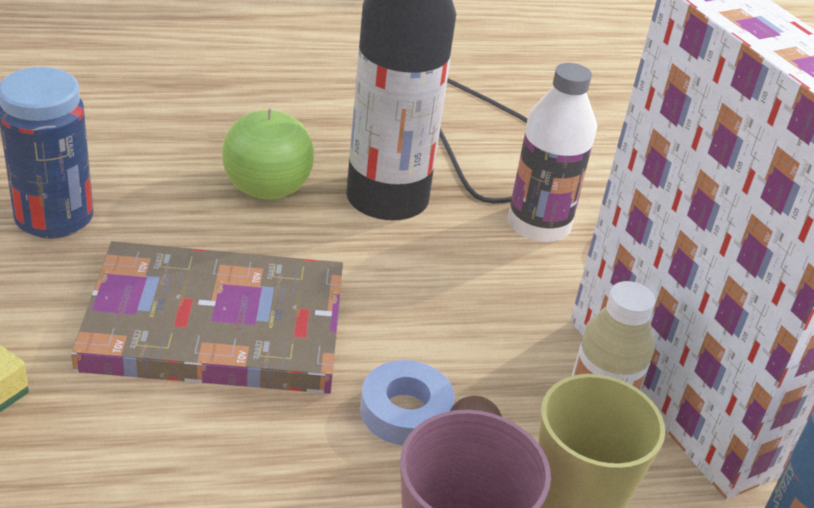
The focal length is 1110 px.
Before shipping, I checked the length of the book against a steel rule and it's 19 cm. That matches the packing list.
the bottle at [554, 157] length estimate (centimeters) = 16
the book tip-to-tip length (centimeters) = 19
